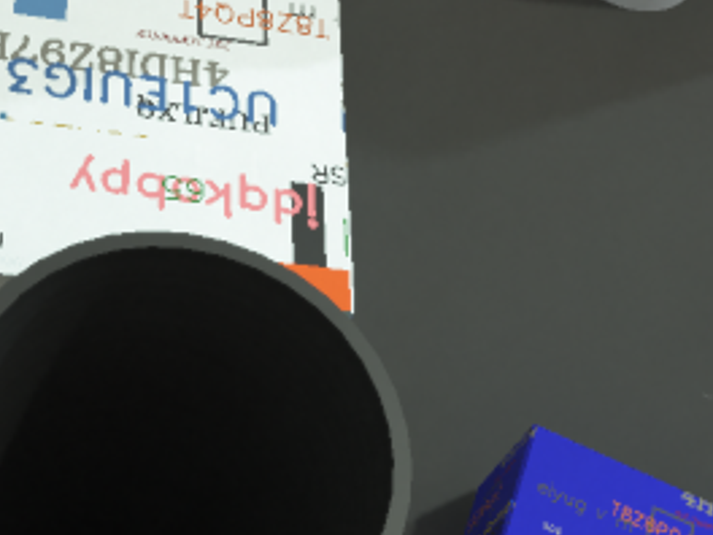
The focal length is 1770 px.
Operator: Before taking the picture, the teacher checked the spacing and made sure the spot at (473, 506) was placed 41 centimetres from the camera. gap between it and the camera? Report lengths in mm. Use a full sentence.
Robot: The scene depth at the spot at (473, 506) is 410mm.
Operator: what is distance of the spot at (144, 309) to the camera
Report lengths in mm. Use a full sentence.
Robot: The spot at (144, 309) sits 304mm from the camera.
